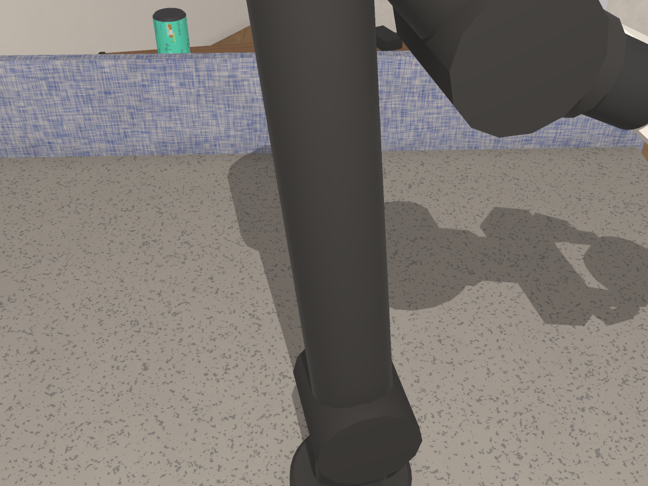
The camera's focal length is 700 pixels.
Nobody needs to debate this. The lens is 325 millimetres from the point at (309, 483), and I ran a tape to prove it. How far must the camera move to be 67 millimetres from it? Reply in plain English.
It works out to 258 millimetres.

